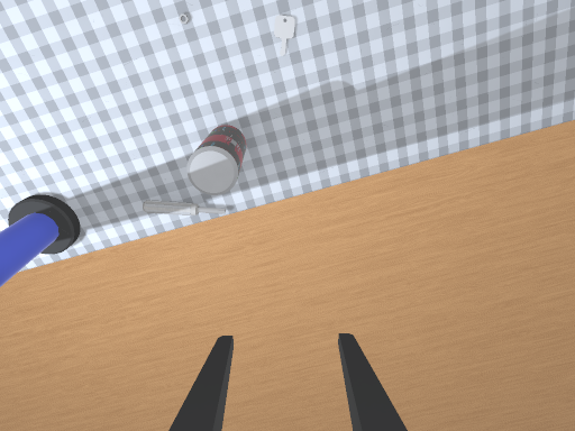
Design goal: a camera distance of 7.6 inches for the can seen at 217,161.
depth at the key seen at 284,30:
16.2 inches
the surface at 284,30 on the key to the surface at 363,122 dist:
6.1 inches
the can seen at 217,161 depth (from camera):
13.5 inches
